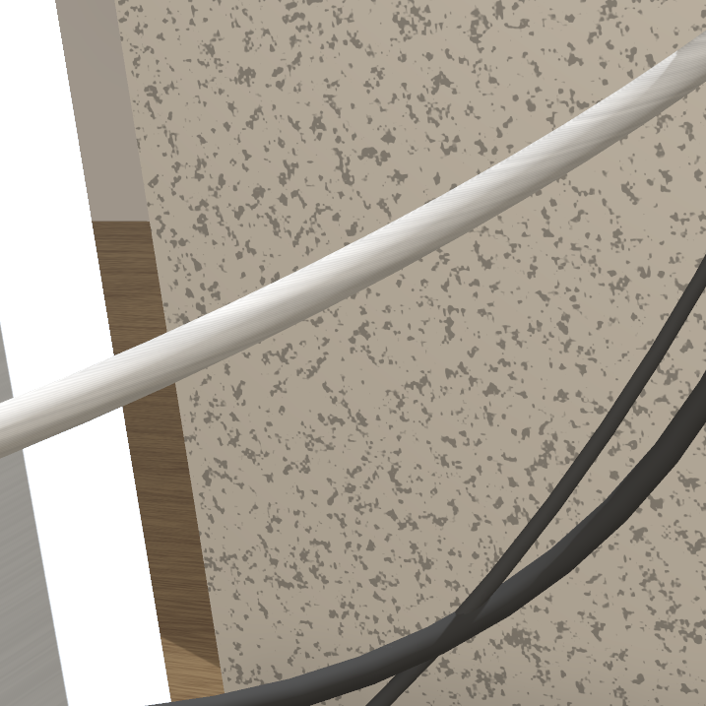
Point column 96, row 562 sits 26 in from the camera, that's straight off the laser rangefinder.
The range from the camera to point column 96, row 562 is 26 in.
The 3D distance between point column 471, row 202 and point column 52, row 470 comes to 12.9 in.
